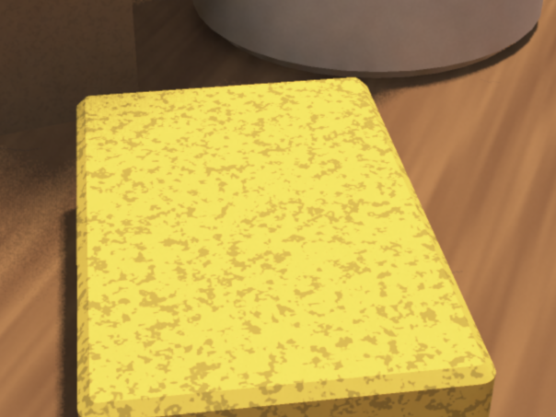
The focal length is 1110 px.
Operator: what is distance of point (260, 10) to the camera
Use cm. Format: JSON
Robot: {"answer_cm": 30.1}
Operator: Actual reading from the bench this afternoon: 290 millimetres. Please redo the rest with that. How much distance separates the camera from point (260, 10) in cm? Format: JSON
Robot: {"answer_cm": 29}
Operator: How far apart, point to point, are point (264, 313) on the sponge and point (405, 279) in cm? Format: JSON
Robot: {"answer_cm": 2.4}
